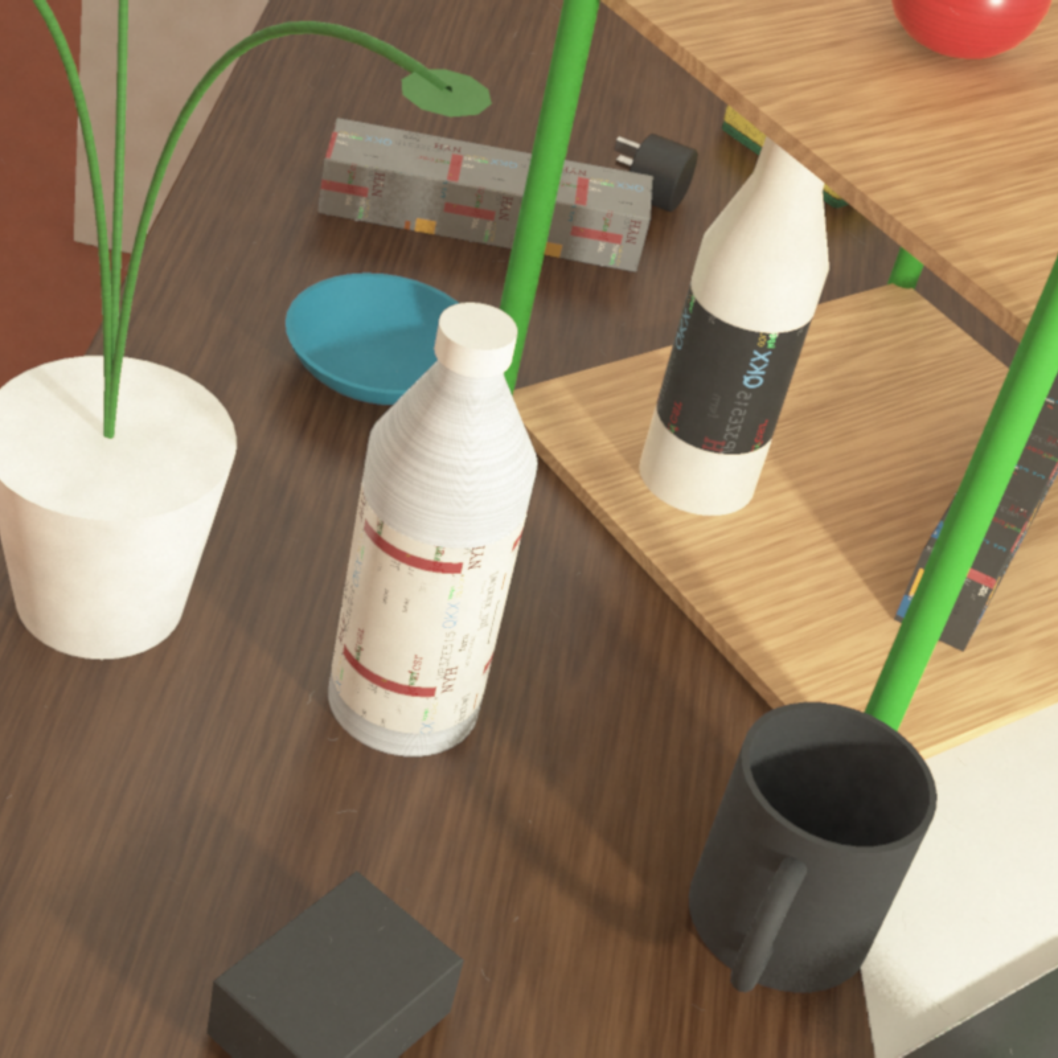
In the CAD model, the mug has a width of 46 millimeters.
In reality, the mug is 46 millimeters wide.
